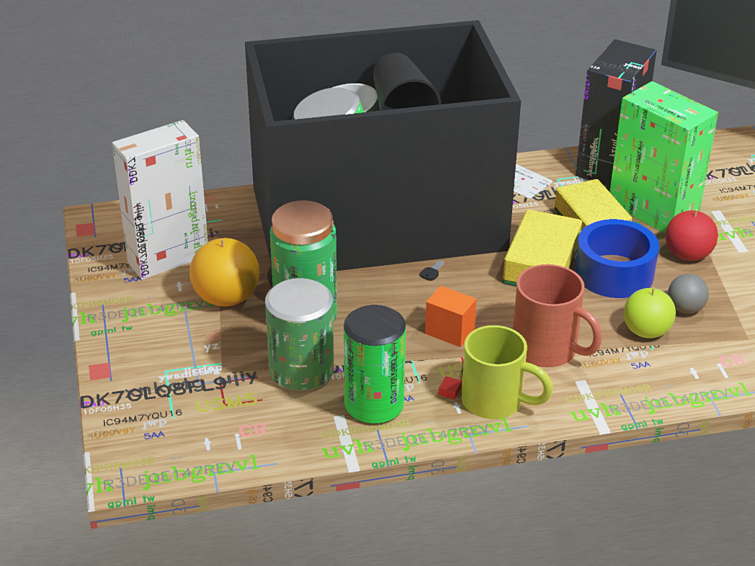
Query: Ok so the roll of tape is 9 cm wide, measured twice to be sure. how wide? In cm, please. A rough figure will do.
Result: 9 cm
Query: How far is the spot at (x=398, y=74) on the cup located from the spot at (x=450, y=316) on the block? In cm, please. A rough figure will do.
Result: About 29 cm
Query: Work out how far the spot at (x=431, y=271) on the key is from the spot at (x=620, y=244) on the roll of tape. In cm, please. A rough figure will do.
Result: About 23 cm
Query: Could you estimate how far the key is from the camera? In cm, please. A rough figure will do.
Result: About 170 cm
